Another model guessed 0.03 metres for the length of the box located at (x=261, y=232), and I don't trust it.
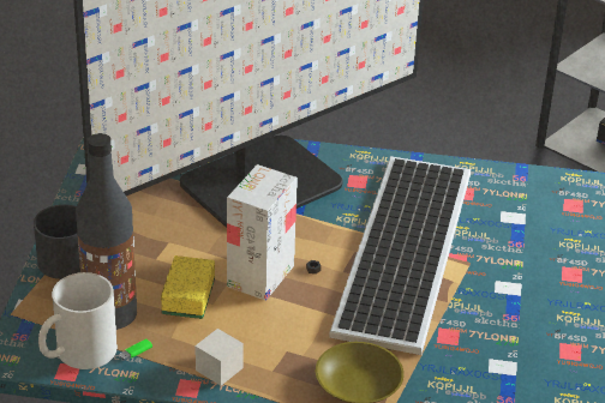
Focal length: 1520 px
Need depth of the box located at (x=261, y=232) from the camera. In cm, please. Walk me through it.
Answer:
Real size ≈ 18.9 cm
Opposite edges: (258, 297), (263, 167)
Apparent size = sqrt((263 - 258)^2 + (297 - 167)^2) = 130 px
Depth = focal length * real size / apparent size = 1520 * 18.9 / 130 = 221.0 cm
